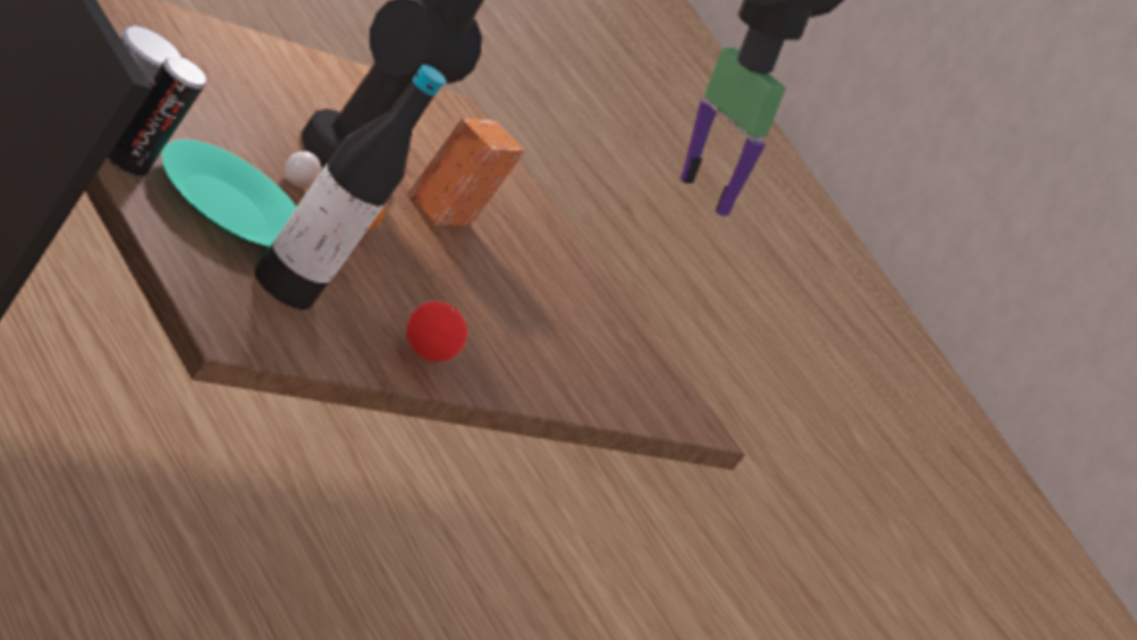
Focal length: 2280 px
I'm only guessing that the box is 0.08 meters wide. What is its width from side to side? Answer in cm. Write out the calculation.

Distance ≈ 290.9 cm
Edges: (438, 152), (492, 192)
Size in the image = √((492 - 438)² + (192 - 152)²) = 67 px
Physical size = distance × size in the image / focal length = 290.9 × 67 / 2280 = 8.5 cm
